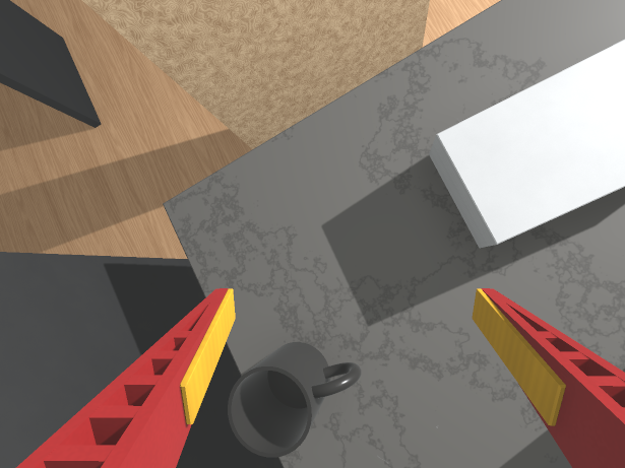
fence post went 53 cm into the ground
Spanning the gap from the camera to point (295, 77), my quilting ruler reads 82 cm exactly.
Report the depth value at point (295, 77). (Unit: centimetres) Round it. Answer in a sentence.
The camera is 82 cm from point (295, 77).
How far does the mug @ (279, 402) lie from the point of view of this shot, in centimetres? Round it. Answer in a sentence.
The depth is 31 cm.
